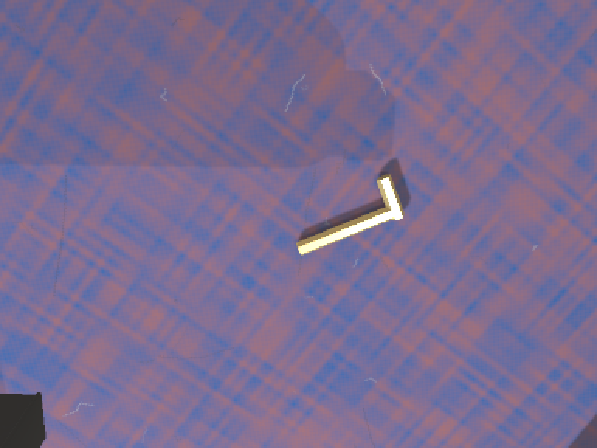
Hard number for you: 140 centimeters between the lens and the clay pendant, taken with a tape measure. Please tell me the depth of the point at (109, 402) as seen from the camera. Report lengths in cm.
24.2 centimetres
